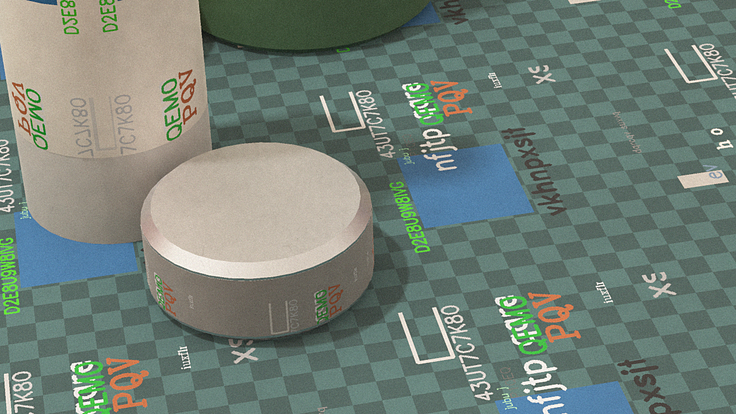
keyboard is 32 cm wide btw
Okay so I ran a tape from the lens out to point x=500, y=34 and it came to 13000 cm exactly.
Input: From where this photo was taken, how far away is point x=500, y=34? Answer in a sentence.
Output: 13000 cm can't be right. It looks like about 85.7 cm.
